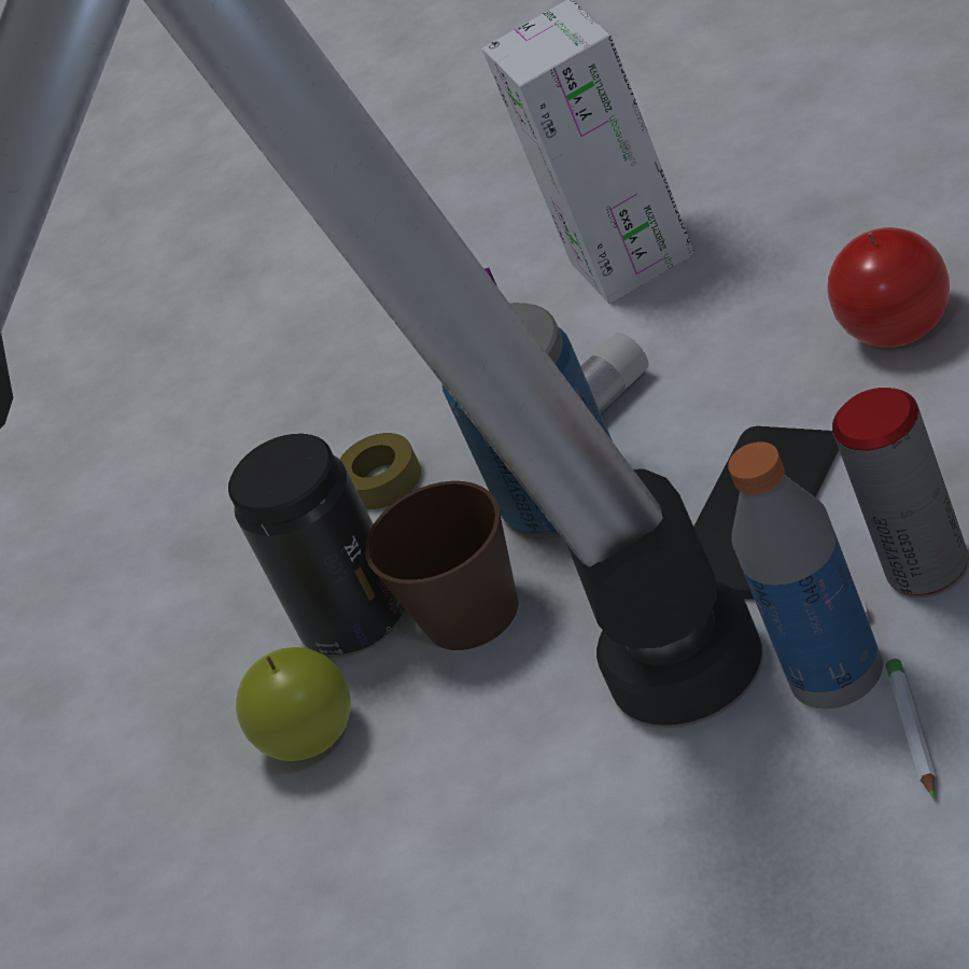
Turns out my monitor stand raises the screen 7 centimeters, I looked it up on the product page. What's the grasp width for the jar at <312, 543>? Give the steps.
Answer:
Distance ≈ 217.9 cm
Edges: (264, 570), (370, 517)
Size in pixels = sqrt((370 - 264)^2 + (570 - 517)^2) = 119 px
Focal length ≈ 3390 px
True size = distance * size in pixels / focal length = 217.9 * 119 / 3390 = 7.6 cm
